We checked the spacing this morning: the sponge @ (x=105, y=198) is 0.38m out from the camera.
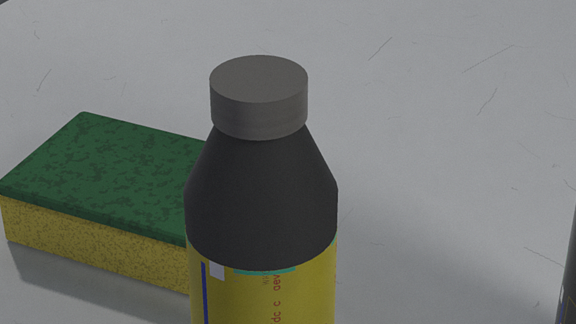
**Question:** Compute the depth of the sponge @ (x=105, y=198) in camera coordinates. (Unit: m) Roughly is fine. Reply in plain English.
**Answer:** Along the camera's viewing axis, the sponge @ (x=105, y=198) is 0.38m out.

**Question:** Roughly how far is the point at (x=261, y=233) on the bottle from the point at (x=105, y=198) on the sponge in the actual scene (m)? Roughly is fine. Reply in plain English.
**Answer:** As the crow flies, the point at (x=261, y=233) on the bottle to the point at (x=105, y=198) on the sponge is 0.12m.

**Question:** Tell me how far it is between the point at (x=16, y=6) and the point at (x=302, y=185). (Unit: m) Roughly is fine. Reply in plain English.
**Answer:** A straight line from the point at (x=16, y=6) to the point at (x=302, y=185) would be 0.34m long.

